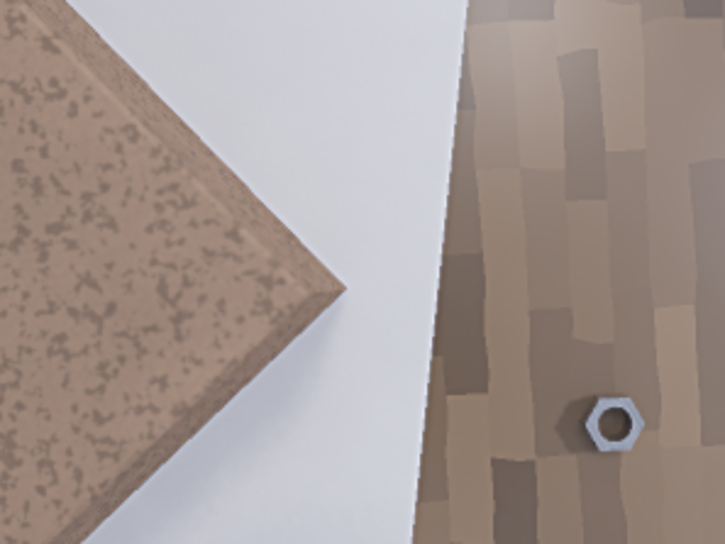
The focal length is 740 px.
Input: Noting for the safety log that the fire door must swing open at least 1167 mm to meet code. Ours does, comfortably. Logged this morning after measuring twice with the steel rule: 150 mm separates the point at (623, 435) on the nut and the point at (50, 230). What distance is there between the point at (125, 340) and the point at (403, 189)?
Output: 94 mm
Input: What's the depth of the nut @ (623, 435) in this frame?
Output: The camera is 197 mm from the nut @ (623, 435).
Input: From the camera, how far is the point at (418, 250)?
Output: It's 204 mm away.
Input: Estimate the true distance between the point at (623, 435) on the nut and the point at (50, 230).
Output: Using the given value, 150 mm.
